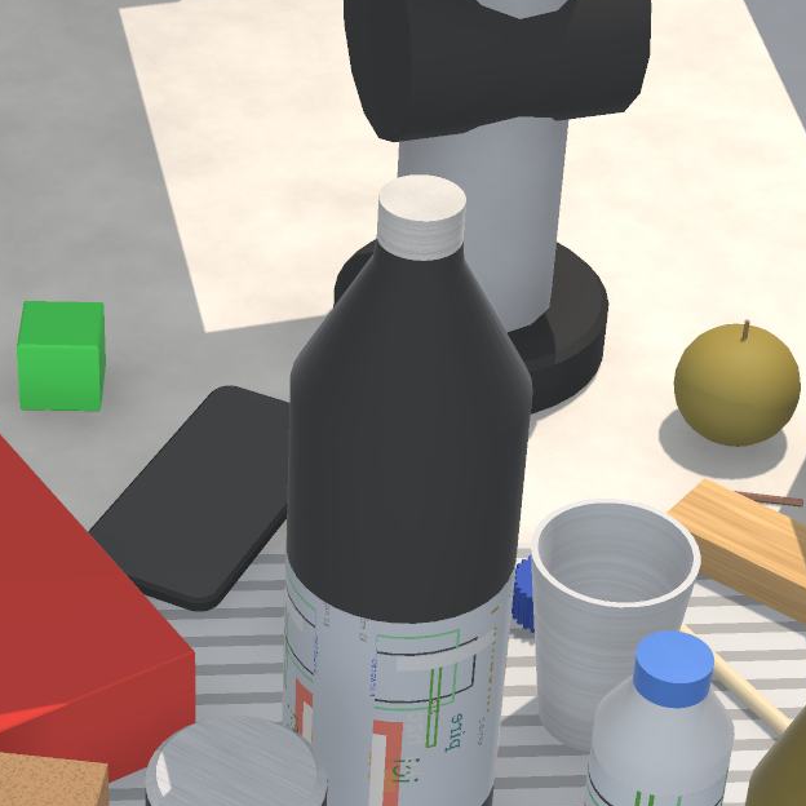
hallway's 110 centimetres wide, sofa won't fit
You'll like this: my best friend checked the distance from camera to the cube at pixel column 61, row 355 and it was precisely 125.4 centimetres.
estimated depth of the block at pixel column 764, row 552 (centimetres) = 116.7
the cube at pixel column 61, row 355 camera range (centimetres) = 125.4
